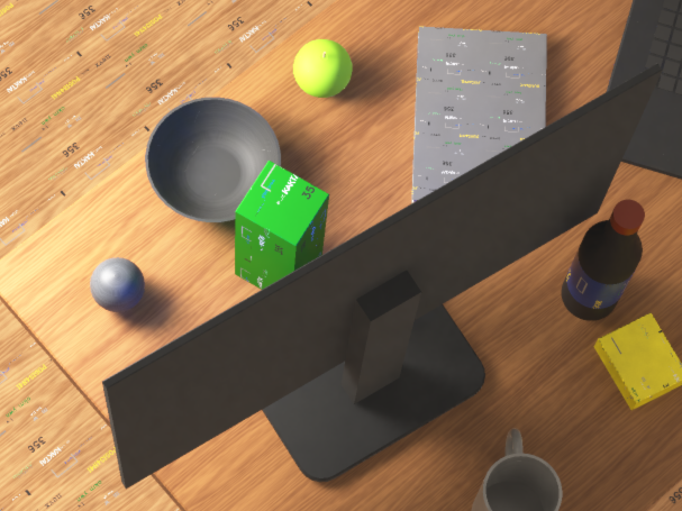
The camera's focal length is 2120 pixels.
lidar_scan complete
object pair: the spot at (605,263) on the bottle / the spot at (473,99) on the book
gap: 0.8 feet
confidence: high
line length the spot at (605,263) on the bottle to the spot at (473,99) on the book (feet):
0.8
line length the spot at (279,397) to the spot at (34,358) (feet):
2.8
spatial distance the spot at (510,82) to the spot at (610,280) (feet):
0.8
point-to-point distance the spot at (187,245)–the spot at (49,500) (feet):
2.3
